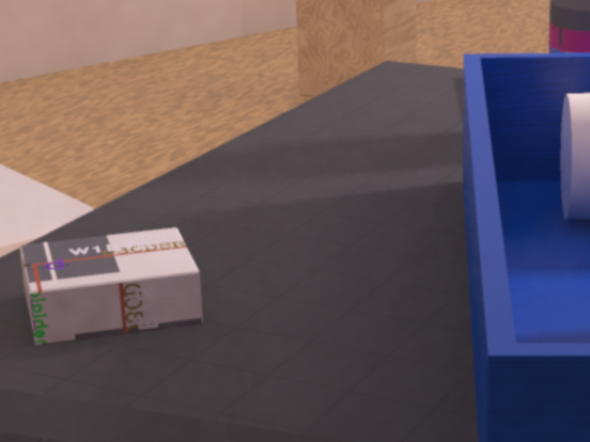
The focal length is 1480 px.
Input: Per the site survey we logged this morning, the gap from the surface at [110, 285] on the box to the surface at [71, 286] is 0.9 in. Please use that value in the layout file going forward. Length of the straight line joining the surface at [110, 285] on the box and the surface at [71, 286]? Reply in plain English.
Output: The vector from the surface at [110, 285] on the box to the surface at [71, 286] has a length of 0.9 in.
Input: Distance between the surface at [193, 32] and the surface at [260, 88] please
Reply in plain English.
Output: The surface at [193, 32] and the surface at [260, 88] are 31.6 in apart.
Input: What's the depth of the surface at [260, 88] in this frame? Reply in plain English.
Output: The depth at the surface at [260, 88] is 222.9 in.
